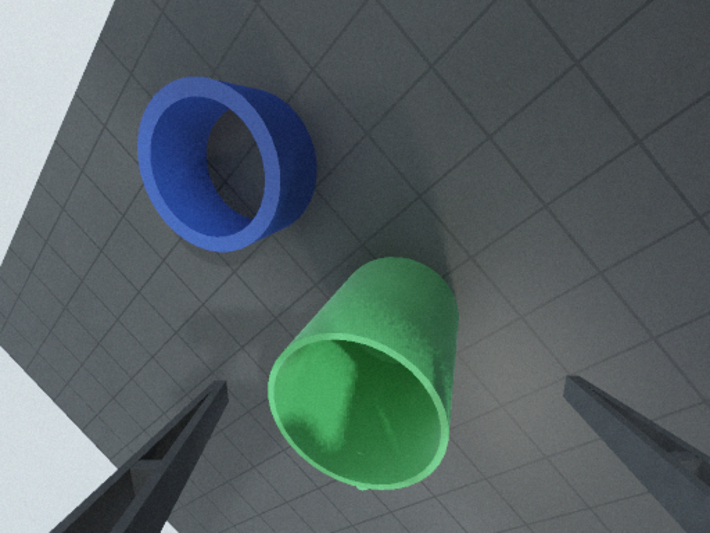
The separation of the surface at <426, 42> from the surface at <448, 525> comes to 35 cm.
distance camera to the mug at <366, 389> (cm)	22
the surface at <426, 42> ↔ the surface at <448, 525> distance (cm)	35
